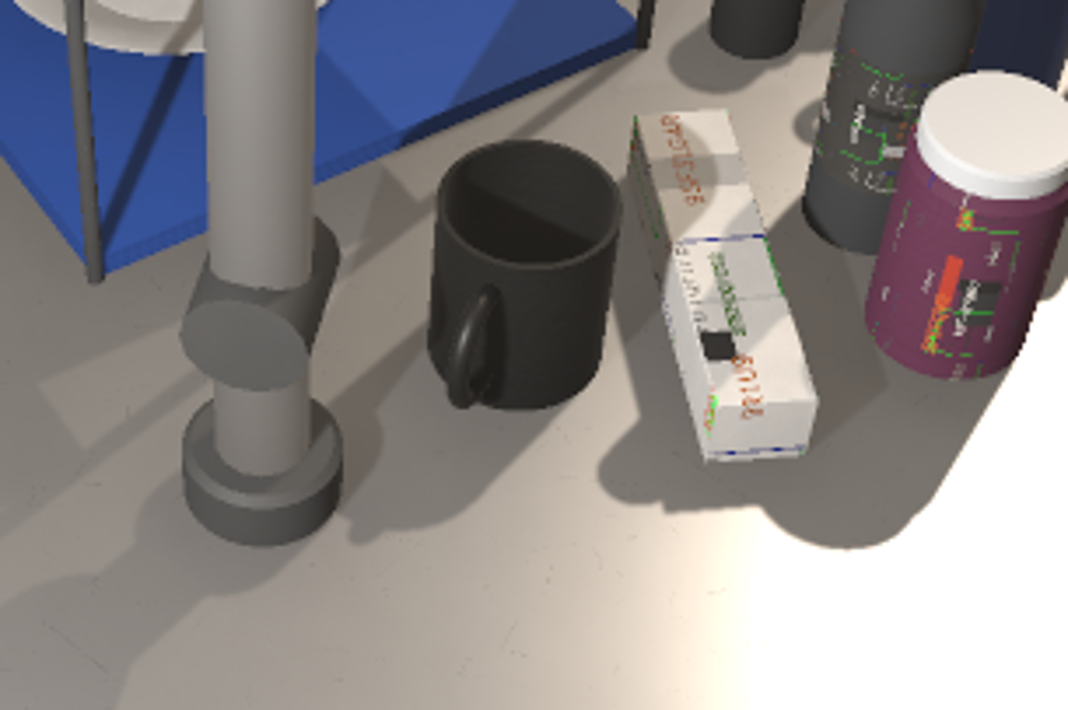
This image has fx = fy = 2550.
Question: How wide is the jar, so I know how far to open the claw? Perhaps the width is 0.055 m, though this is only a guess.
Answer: 0.071 m

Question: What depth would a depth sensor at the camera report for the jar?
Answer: Depth: 1.086 m.

